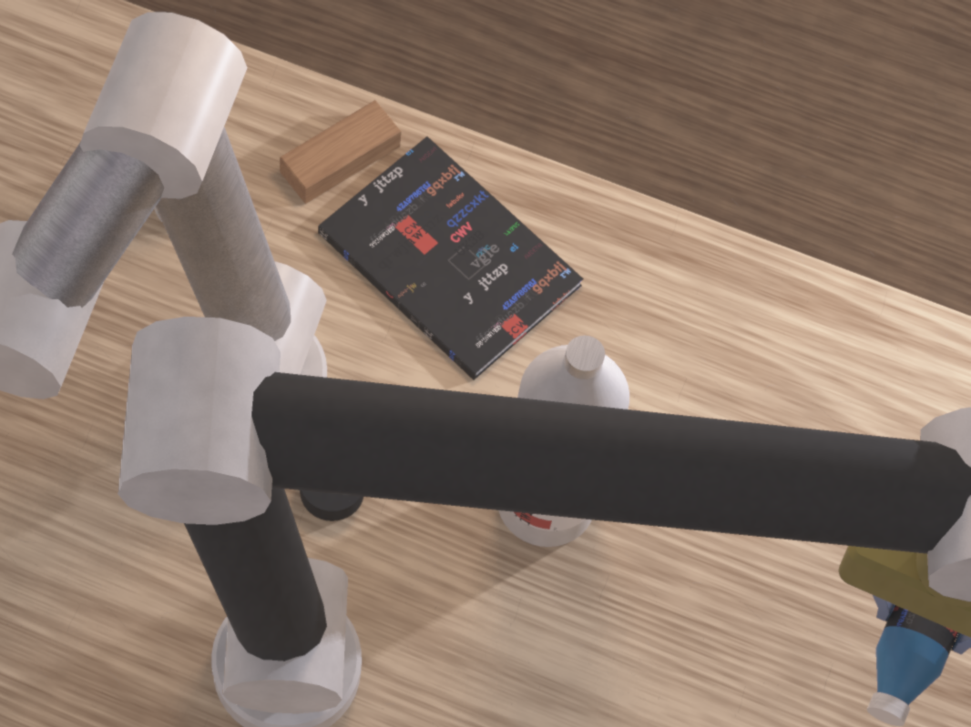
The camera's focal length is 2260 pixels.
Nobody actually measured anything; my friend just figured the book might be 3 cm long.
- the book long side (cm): 21
